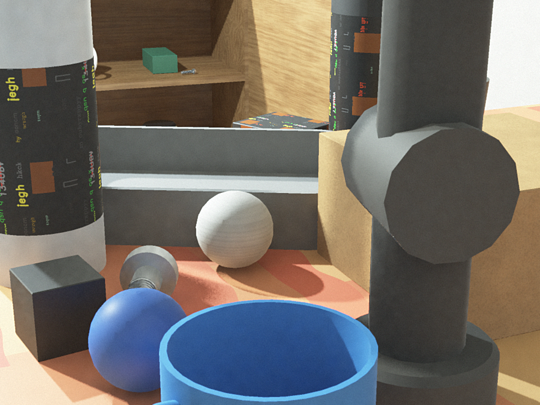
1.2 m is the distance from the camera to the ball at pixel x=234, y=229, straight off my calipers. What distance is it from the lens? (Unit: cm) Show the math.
Depth = 120.0 cm (your figure)
So the depth is 120.0 cm.
